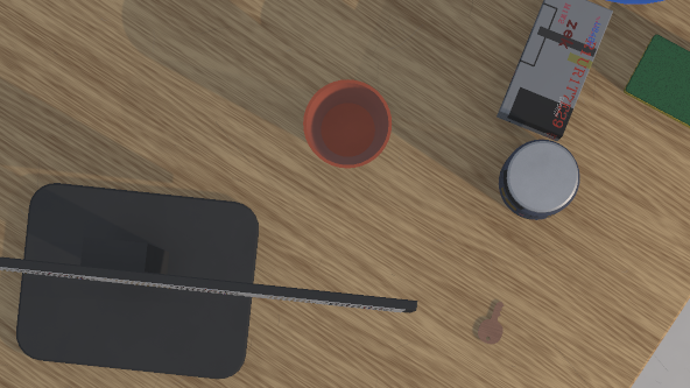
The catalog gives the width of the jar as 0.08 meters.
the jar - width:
0.08 meters.
